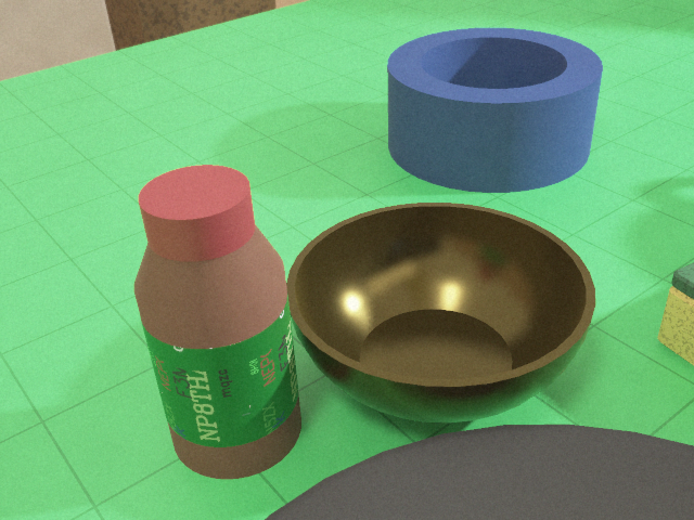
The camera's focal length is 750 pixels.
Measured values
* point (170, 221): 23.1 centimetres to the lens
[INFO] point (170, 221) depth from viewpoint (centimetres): 23.1
